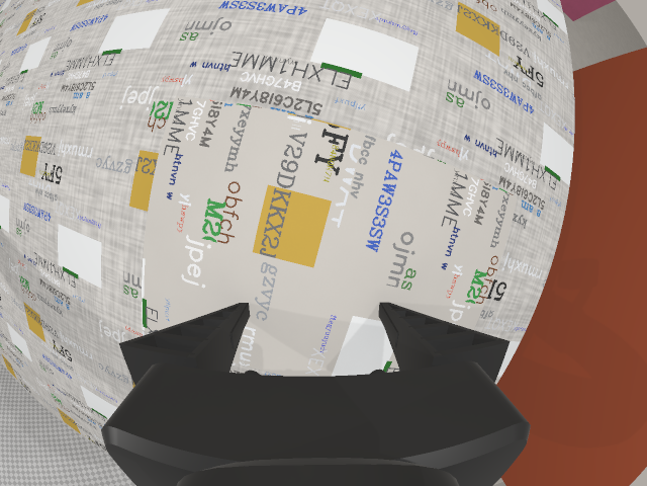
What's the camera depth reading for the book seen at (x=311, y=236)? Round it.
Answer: 13 cm.
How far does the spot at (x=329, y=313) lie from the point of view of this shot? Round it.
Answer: 14 cm.
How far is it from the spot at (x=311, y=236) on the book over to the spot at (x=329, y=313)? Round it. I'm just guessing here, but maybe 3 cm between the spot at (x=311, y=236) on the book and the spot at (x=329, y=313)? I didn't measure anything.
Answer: 4 cm.
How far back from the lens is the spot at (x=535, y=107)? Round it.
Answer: 14 cm.
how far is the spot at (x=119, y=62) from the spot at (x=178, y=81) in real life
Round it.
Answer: 7 cm.
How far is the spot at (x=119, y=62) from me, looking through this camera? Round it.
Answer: 12 cm.
